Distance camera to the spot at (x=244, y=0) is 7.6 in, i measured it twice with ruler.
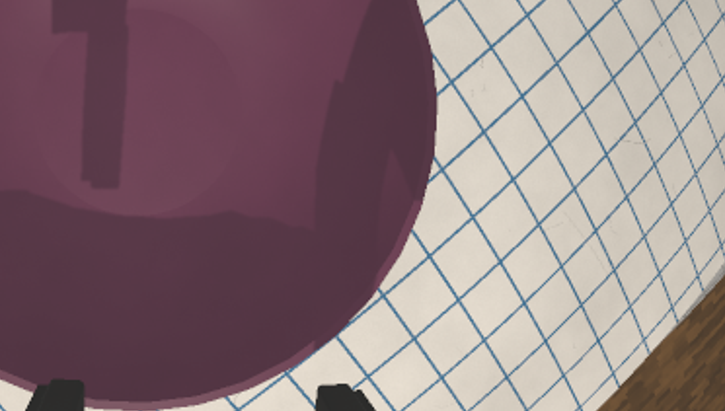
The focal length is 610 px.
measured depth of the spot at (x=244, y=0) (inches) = 7.6
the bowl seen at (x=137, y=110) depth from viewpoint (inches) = 7.5
